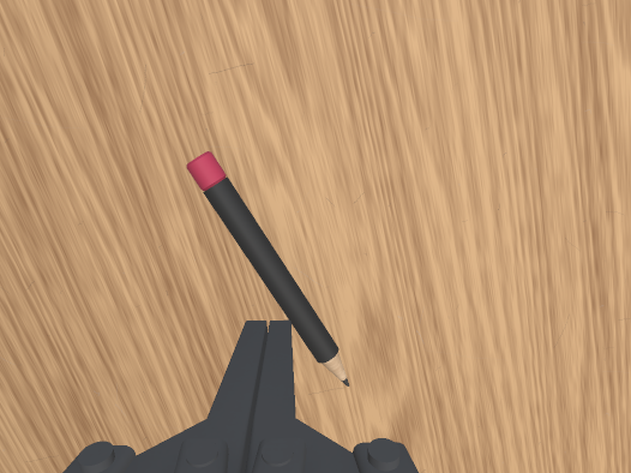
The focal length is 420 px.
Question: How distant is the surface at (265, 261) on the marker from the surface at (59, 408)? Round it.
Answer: approx. 14 centimetres

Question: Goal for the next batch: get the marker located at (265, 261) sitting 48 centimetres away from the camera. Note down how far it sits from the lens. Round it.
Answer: approx. 18 centimetres

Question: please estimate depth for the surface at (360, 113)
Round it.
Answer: approx. 18 centimetres

